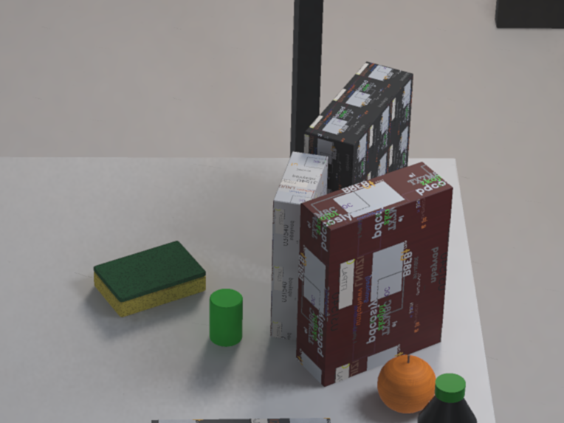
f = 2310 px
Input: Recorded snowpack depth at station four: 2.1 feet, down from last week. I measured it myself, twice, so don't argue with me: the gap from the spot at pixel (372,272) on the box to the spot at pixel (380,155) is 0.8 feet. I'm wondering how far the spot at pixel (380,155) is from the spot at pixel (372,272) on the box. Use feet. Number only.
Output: 0.8
